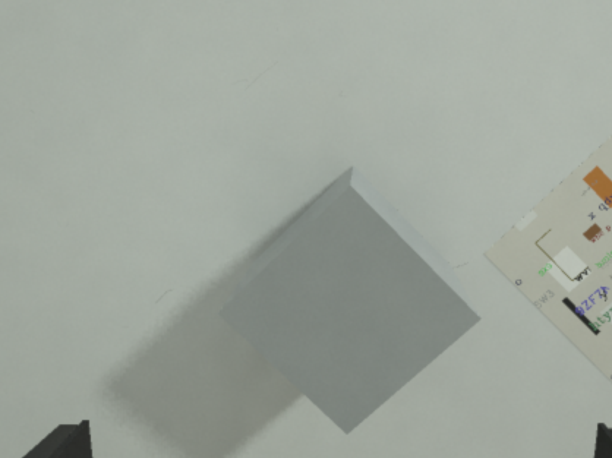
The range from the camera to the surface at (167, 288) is 20 cm.
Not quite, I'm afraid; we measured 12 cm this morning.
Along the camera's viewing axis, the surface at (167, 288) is 12 cm out.
